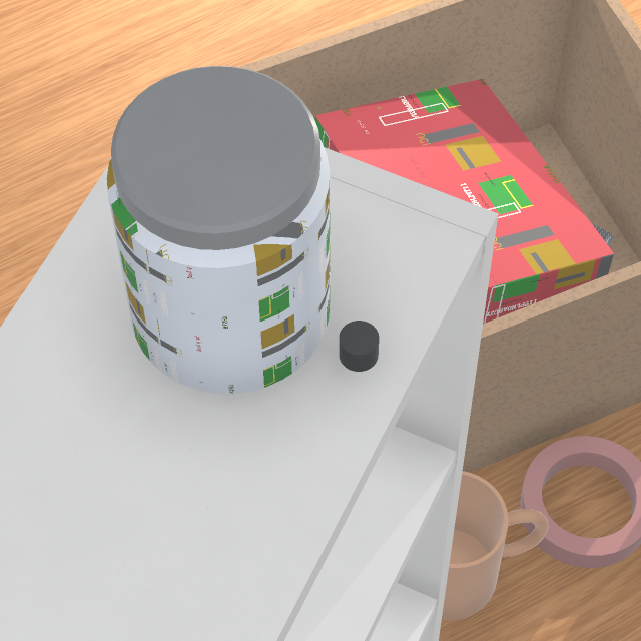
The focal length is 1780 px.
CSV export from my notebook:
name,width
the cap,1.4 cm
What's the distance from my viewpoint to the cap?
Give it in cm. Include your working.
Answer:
Physical span = 1.4 cm (given)
Endpoints: (339, 346), (378, 346)
Apparent span = 378 - 339 = 39 px
Depth = focal length * physical span / apparent span = 1780 * 1.4 / 39 = 63.9 cm
